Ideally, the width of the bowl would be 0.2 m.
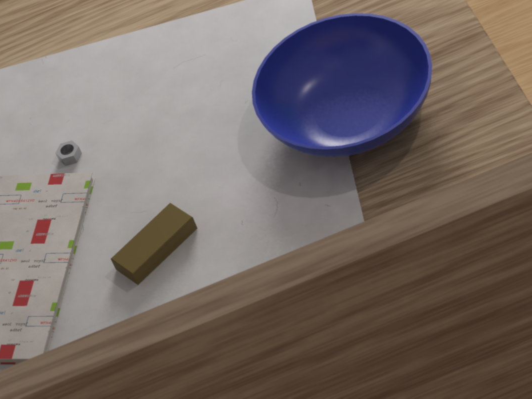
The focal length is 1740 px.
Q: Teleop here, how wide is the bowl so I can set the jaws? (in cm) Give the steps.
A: Distance from the camera ≈ 149.3 cm
Opposite edges: (256, 114), (430, 56)
Size in the image = √((430 − 256)² + (114 − 56)²) = 183 px
Real size = distance from the camera × size in the image / focal length = 149.3 × 183 / 1740 = 15.7 cm
